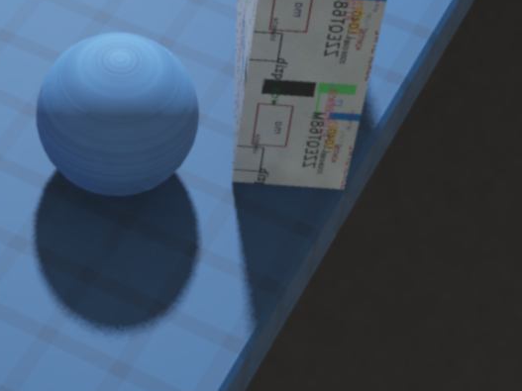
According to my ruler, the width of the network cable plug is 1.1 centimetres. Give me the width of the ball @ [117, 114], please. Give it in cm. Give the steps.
Distance from the camera ≈ 52.1 cm
Endpoints: (37, 114), (198, 114)
Span in the image = 198 - 37 = 161 px
Focal length ≈ 1640 px
Actual span = distance from the camera · span in the image / focal length = 52.1 · 161 / 1640 = 5.1 cm
